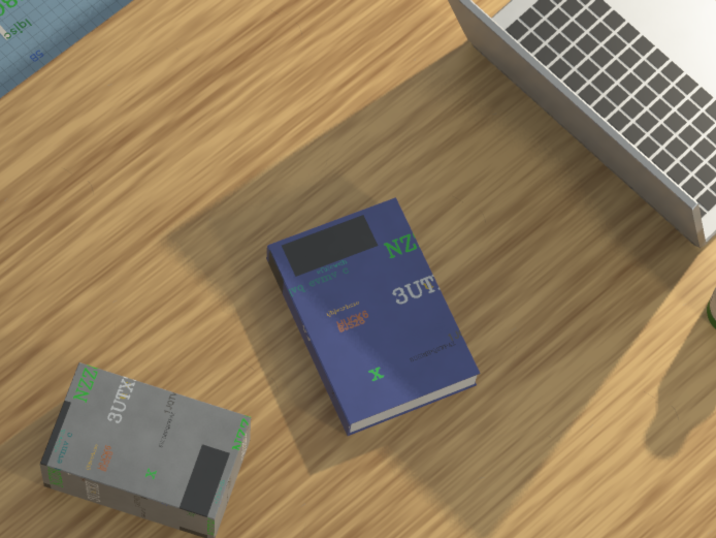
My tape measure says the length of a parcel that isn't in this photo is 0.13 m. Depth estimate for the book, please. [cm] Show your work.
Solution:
True size ~ 19.3 cm
Opposite edges: (330, 222), (415, 408)
Size in pixels = sqrt((415 - 330)**2 + (408 - 222)**2) = 205 px
Focal length ~ 2410 px
Distance = focal length * true size / size in pixels = 2410 * 19.3 / 205 = 226.9 cm
